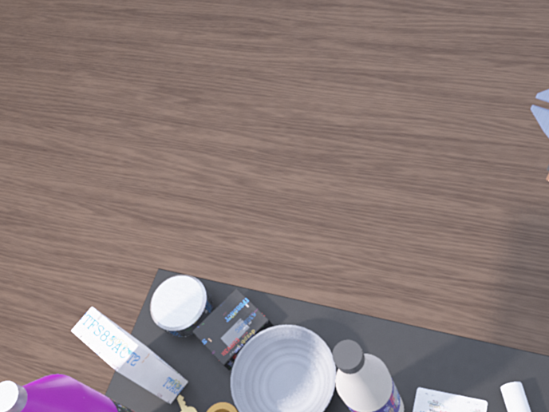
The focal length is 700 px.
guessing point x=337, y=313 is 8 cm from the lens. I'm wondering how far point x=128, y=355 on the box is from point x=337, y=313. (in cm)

29

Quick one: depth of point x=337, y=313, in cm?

96

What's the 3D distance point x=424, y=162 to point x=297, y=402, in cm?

132.2

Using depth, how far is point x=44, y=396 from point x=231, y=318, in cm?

31.6

